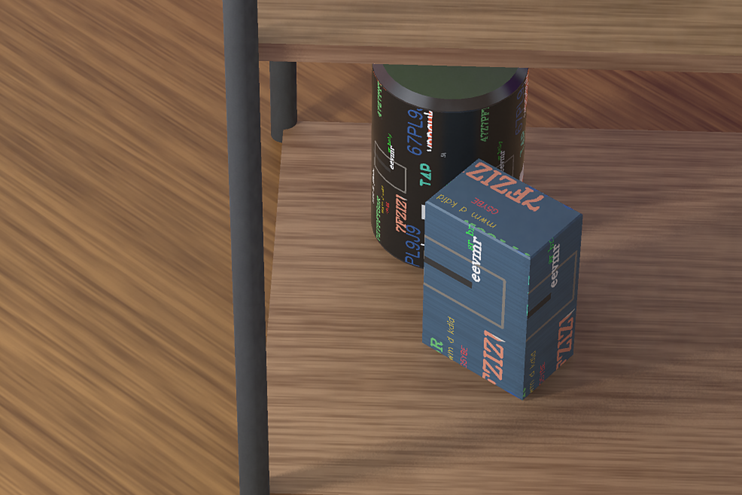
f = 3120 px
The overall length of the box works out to 0.1 m.
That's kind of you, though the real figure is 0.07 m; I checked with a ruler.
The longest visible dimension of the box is 0.07 m.
